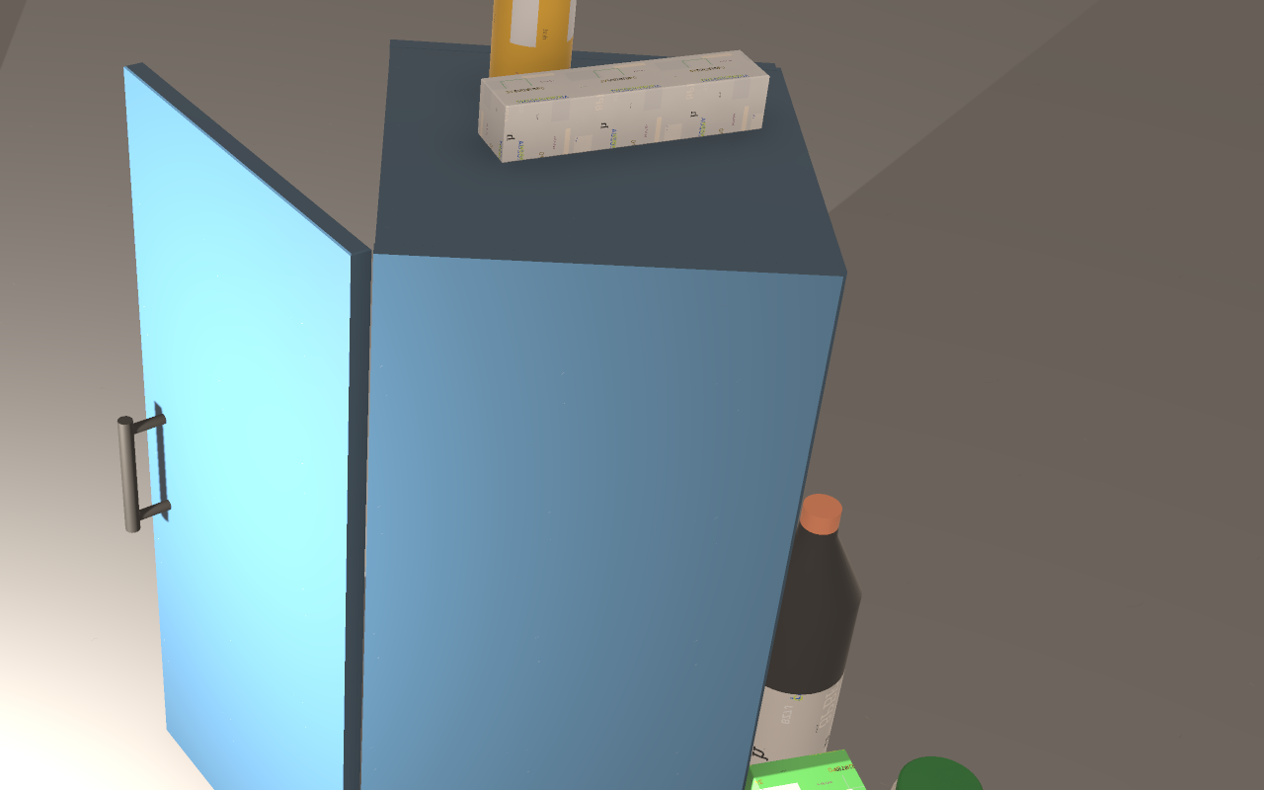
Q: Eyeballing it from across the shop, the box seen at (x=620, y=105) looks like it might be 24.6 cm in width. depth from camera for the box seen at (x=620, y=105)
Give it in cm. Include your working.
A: Actual size ~ 5.4 cm
Endpoints: (619, 63), (628, 145)
Size in the image = sqrt((628 - 619)**2 + (145 - 63)**2) = 82 px
Focal length ~ 1810 px
Distance = focal length * actual size / size in the image = 1810 * 5.4 / 82 = 119.2 cm
